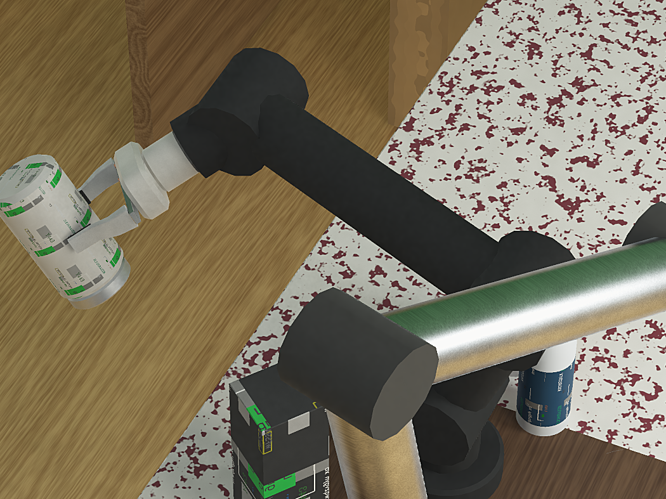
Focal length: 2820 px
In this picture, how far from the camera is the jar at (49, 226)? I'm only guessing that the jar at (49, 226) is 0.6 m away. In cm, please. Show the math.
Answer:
Real size: about 16.3 cm
Edge pixels: (11, 167), (110, 298)
Size in the image = sqrt((110 - 11)^2 + (298 - 167)^2) = 164 px
Distance = focal length * real size / size in the image = 2820 * 16.3 / 164 = 280.3 cm
